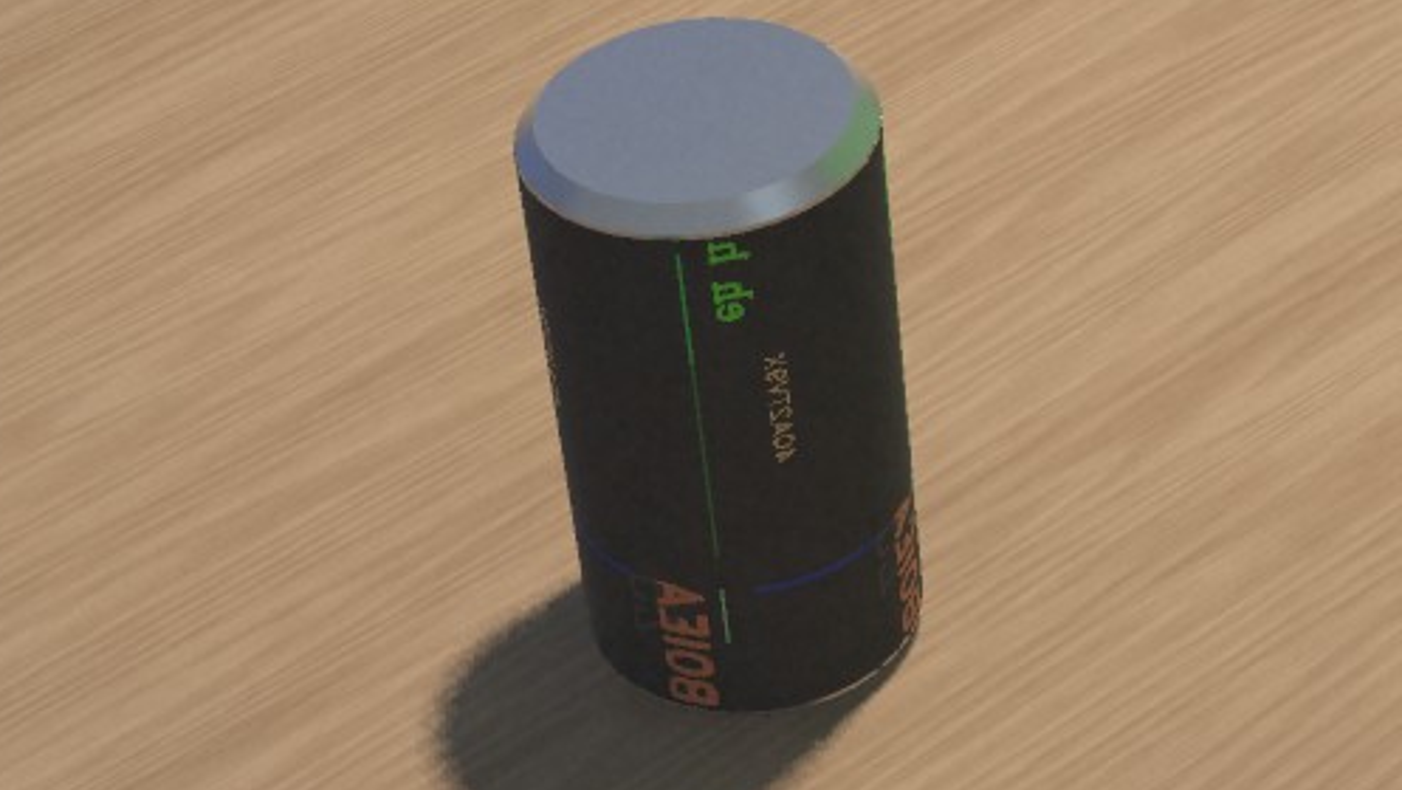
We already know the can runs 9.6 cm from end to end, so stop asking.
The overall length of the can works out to 9.6 cm.
